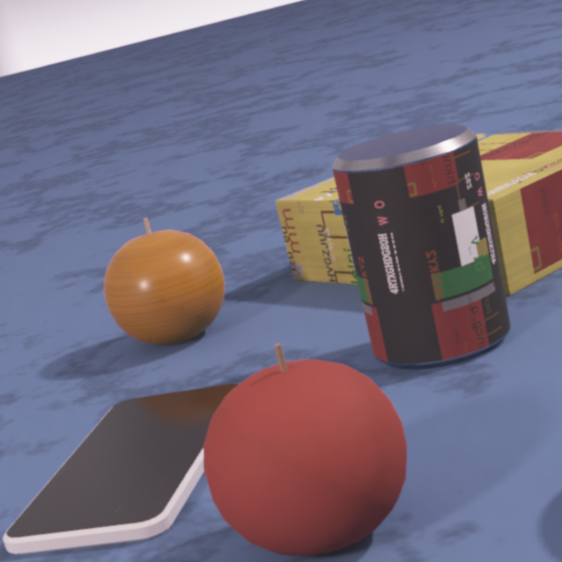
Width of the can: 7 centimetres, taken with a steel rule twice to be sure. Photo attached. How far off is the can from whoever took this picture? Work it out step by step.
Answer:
True size = 7.0 cm, as given
Edge pixels: (353, 262), (493, 234)
Size in pixels = sqrt((493 - 353)^2 + (262 - 234)^2) = 143 px
Focal length: about 1230 px
Depth = focal length * true size / size in pixels = 1230 * 7.0 / 143 = 60.2 cm
